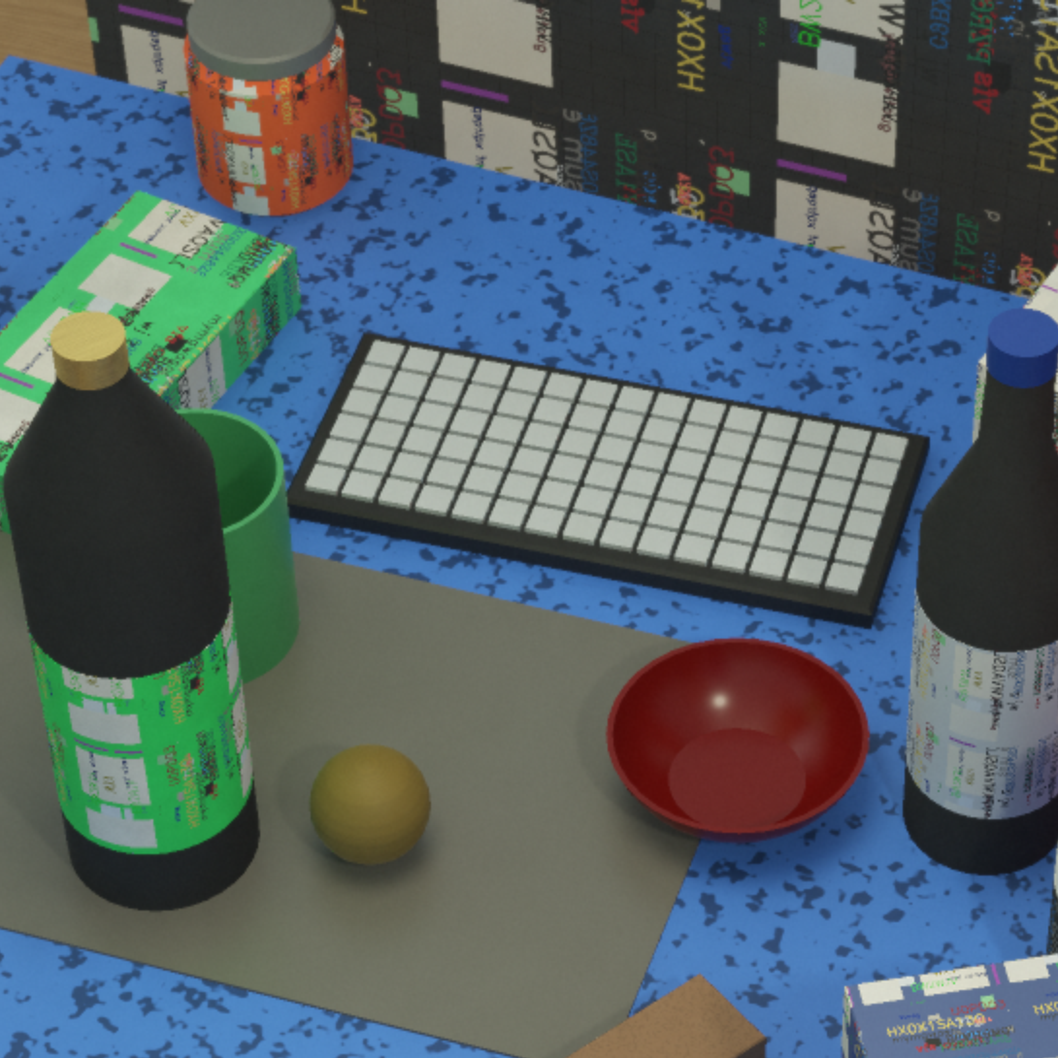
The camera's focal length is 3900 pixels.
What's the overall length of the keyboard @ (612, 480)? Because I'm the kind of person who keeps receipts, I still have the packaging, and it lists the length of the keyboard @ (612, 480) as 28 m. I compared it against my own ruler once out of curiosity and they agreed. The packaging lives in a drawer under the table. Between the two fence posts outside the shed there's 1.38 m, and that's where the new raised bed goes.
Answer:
28 m can't be right. It looks like about 0.3 m.
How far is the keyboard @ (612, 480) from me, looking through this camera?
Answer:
1.94 m
